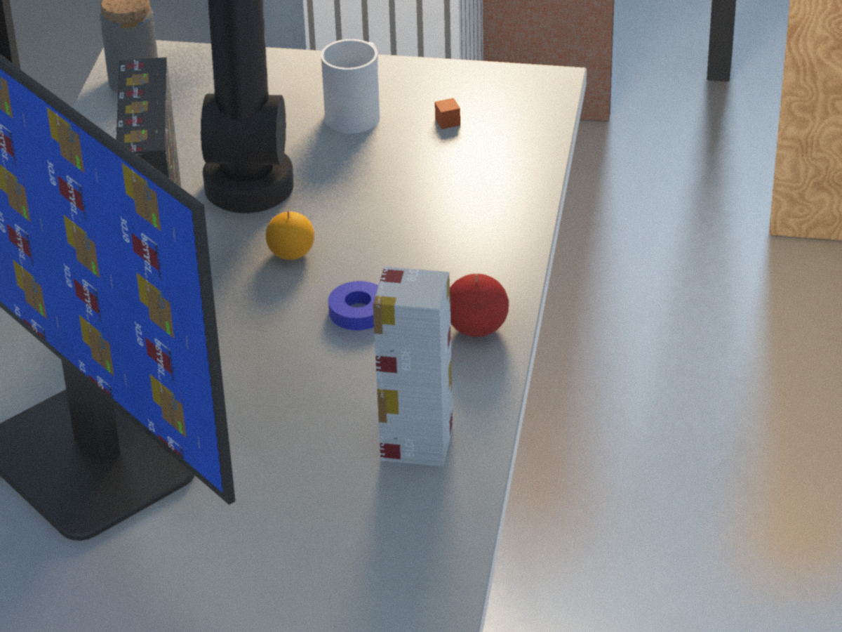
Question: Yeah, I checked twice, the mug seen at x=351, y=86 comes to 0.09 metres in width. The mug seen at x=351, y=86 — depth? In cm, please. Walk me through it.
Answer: Physical span ≈ 9.0 cm (your figure)
Edges: (323, 87), (378, 85)
Apparent span = √((378 − 323)² + (87 − 85)²) = 55 px
Focal length ≈ 2200 px
Depth = focal length × physical span / apparent span = 2200 × 9.0 / 55 = 360.0 cm
